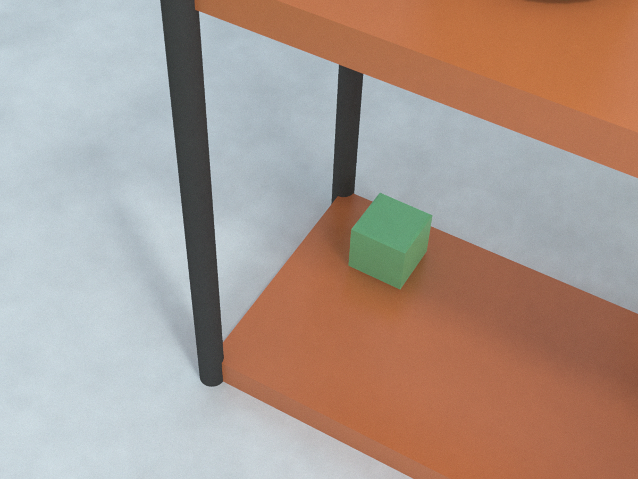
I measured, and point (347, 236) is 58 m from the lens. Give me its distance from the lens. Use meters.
Roughly 0.633 m. The 58 m figure must have the wrong number or unit.
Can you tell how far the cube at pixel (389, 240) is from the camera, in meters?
about 0.585 m
